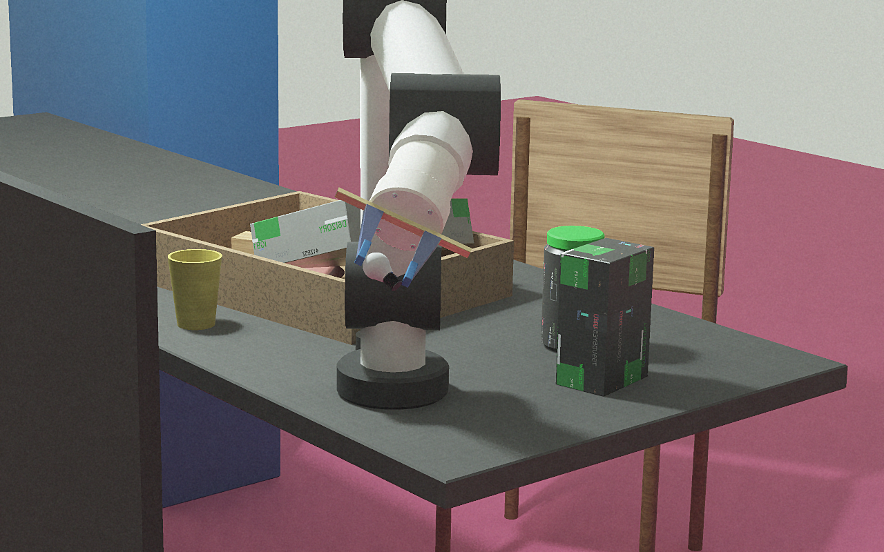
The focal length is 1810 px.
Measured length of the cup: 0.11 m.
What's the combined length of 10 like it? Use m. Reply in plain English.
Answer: That comes to 1.1 m.
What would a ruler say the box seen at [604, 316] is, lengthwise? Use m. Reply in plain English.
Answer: Along its longest axis, the box seen at [604, 316] measures 0.19 m.
